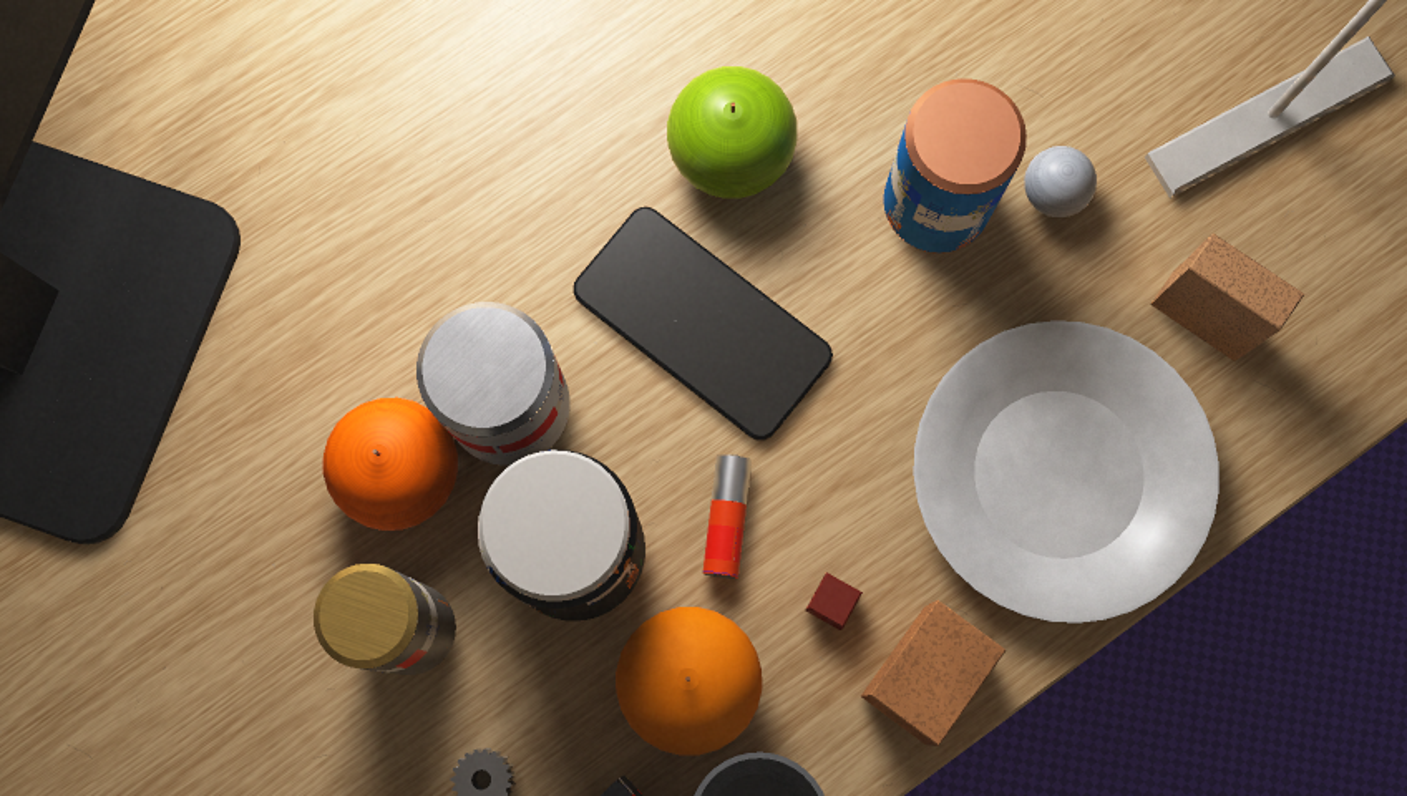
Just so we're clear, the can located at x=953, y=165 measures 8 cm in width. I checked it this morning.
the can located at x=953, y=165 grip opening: 8 cm
